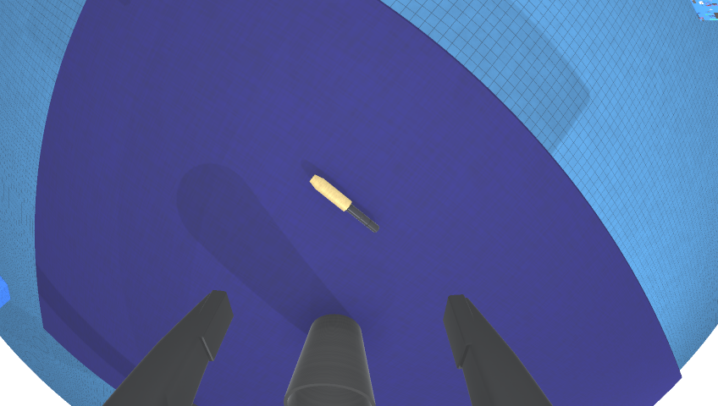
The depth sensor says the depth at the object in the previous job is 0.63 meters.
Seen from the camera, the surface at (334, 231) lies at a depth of 0.24 meters.
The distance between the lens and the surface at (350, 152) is 0.22 meters.
